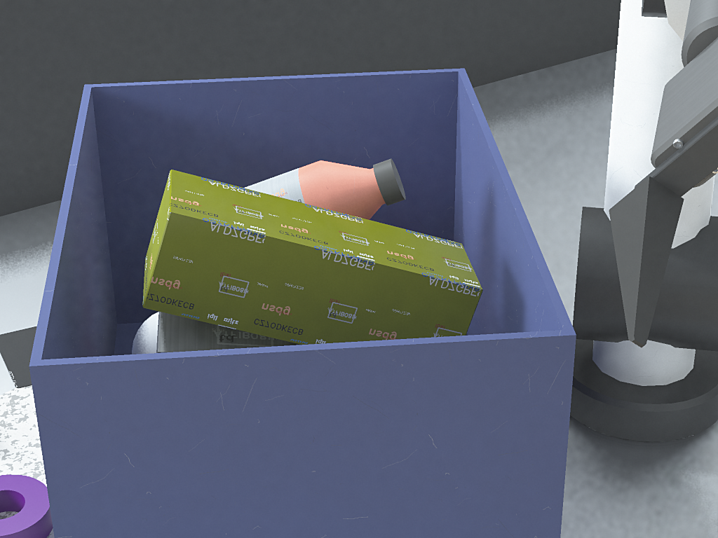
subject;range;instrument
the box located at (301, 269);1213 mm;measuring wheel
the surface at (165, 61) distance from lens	1979 mm
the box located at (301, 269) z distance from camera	1213 mm
